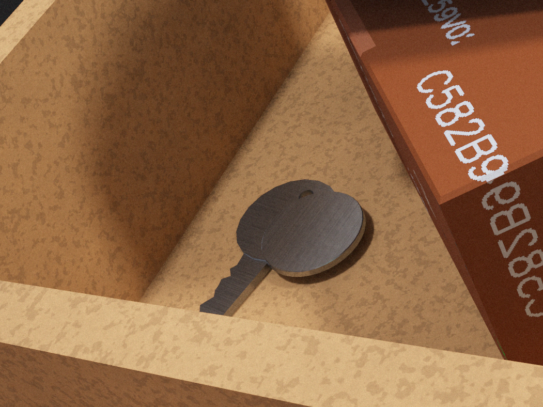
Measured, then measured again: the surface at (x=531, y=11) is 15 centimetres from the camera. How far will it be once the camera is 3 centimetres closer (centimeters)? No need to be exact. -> 12 centimetres
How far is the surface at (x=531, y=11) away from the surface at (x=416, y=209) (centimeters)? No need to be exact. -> 5 centimetres
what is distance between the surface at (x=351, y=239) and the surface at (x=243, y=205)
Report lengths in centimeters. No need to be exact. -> 3 centimetres
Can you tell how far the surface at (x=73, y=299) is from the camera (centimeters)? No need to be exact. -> 13 centimetres
